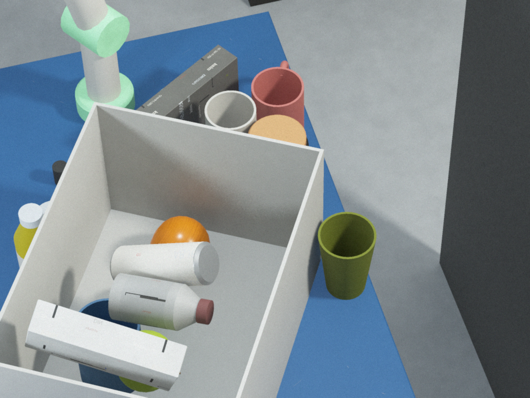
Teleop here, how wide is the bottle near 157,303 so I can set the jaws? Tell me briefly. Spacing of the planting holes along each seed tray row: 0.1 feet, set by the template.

The bottle near 157,303 measures 0.2 feet across.

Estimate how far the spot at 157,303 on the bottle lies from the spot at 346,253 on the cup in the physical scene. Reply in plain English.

Straight-line distance, the spot at 346,253 on the cup to the spot at 157,303 on the bottle: 1 foot.

